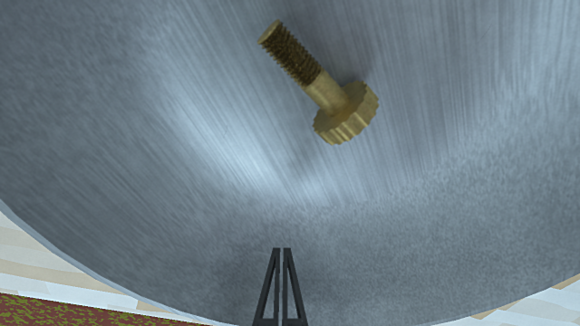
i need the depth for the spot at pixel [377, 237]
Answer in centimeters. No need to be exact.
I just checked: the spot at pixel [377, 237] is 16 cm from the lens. 16 cm
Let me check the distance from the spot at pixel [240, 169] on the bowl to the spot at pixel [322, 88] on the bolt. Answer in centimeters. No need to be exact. 6 cm
